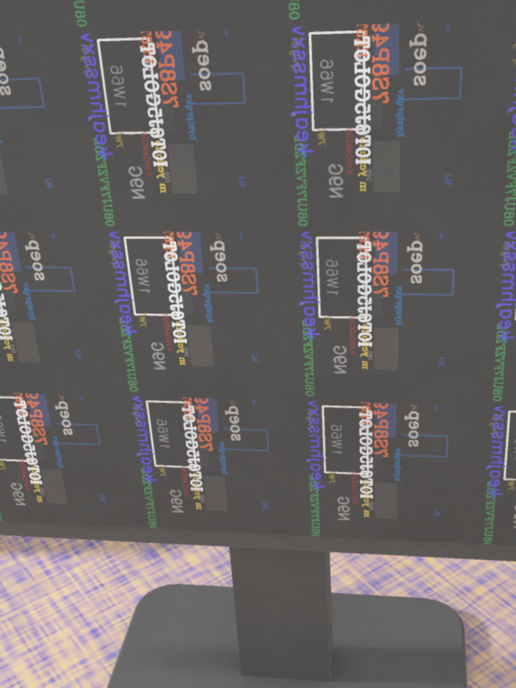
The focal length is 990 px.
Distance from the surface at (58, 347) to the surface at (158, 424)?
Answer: approx. 6.6 cm
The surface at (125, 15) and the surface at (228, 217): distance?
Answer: approx. 9.8 cm
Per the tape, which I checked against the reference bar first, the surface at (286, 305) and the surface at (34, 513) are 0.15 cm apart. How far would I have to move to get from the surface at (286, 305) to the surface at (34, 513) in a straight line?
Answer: It looks closer to 20.1 cm, so I'd double-check that 0.15 cm.
